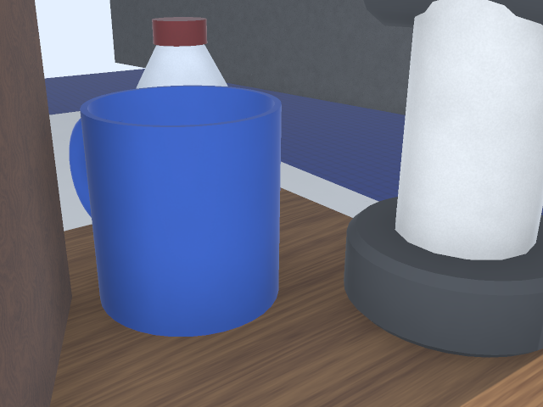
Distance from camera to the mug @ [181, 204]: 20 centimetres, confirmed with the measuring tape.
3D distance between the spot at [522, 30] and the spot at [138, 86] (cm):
17
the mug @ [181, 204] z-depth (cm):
20
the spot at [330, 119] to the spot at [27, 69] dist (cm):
270.7
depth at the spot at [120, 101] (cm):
24.4
